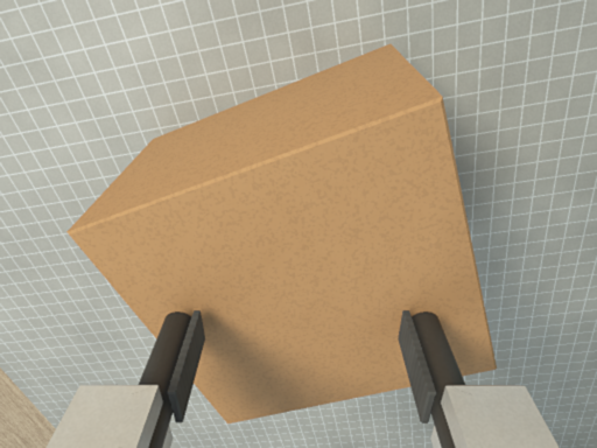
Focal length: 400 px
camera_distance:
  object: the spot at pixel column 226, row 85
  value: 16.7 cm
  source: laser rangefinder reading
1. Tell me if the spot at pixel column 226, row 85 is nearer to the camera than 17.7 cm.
yes
